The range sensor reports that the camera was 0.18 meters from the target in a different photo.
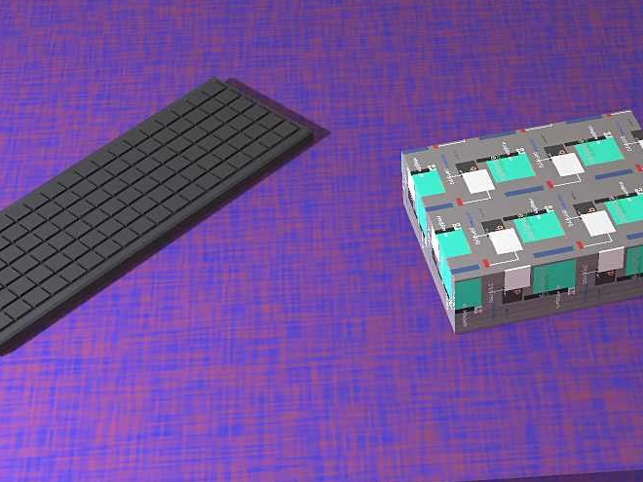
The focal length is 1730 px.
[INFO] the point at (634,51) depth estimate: 1.65 meters.
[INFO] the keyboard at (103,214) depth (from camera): 1.49 meters.
